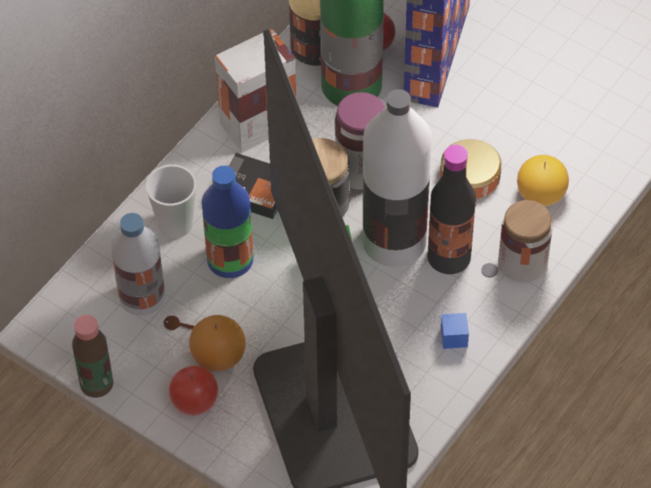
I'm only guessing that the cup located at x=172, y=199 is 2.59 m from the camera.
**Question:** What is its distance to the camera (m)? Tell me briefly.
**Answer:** Estimated at 2.99 m.

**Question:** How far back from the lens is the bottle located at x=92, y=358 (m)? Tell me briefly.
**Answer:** I'd say 2.76 m.

